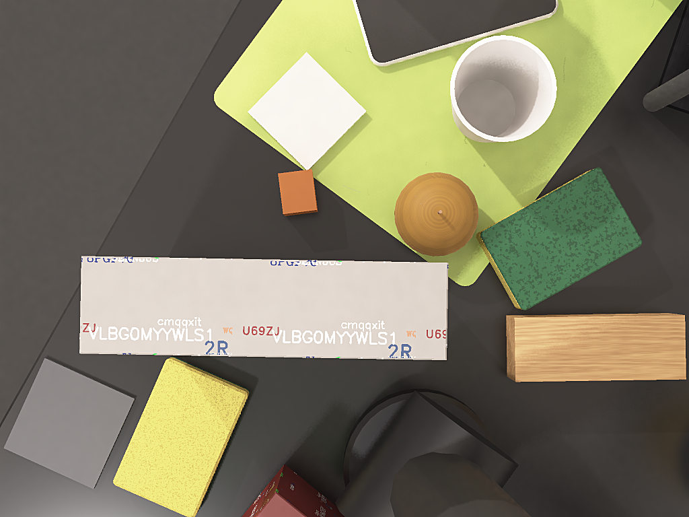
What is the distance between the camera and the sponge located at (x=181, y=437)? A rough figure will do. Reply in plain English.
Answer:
Looks like 94 cm.
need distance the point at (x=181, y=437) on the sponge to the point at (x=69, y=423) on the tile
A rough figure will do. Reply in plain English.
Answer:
approx 9 cm
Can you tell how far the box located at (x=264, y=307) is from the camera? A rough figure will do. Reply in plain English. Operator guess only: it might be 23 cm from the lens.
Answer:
About 65 cm from the camera.
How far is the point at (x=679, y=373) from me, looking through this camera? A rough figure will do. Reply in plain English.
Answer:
Roughly 92 cm from the viewpoint.
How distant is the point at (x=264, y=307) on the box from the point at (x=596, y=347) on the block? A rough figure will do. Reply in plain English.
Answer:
approx 35 cm
